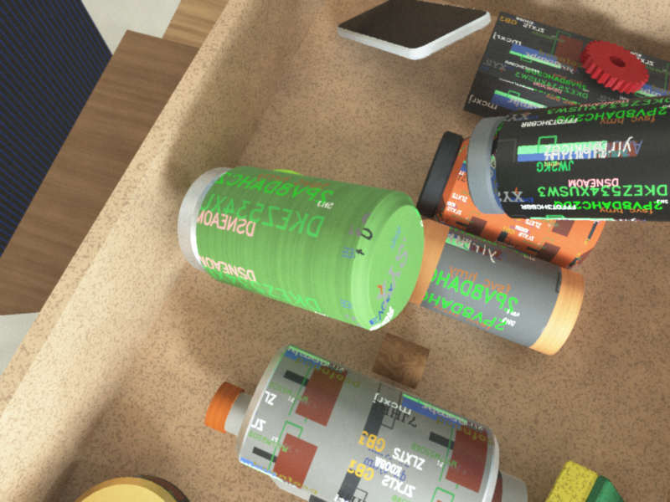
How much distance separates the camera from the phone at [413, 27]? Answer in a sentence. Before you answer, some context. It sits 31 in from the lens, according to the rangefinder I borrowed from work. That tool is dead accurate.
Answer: The depth is 31 in.
